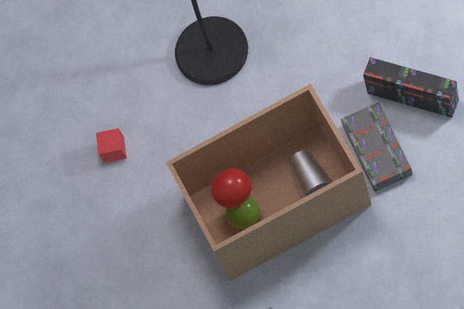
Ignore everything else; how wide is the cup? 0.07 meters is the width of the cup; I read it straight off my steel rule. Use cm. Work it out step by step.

Physical size = 7.0 cm (given)
So the width is 7.0 cm.
